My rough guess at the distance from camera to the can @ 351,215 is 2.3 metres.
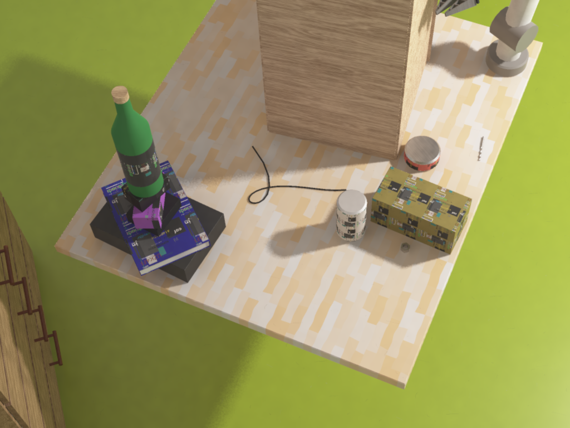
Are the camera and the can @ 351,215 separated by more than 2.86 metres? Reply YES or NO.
NO
